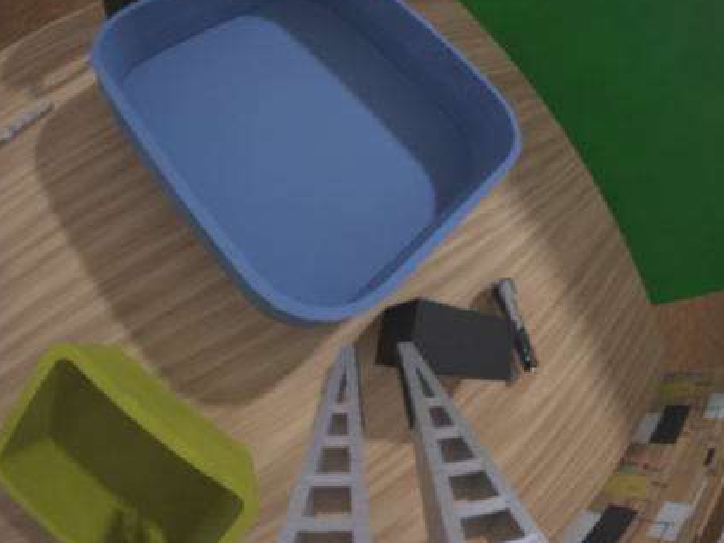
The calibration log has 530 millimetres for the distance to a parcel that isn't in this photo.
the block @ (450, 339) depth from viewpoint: 209 millimetres
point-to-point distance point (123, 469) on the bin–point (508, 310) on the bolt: 305 millimetres
